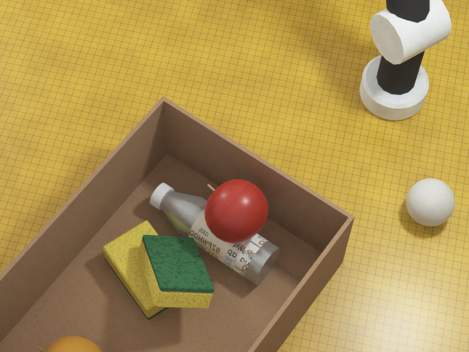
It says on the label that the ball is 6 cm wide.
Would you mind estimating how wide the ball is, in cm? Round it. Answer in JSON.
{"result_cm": 6}
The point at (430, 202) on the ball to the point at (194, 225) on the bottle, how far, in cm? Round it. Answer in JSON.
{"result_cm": 30}
